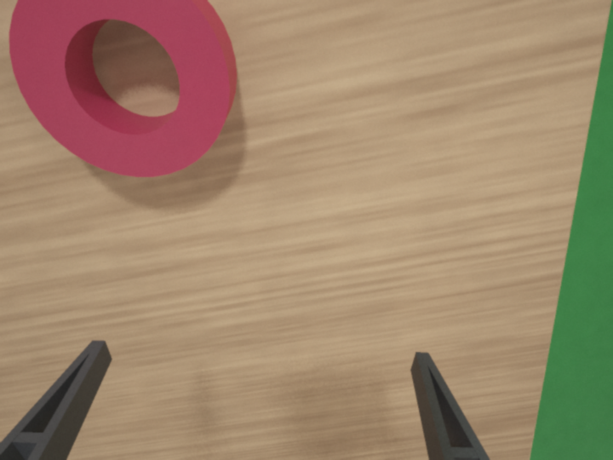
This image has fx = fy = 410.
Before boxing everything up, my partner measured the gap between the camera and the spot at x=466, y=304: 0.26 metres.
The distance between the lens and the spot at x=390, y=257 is 0.24 metres.
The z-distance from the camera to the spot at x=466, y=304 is 0.26 metres.
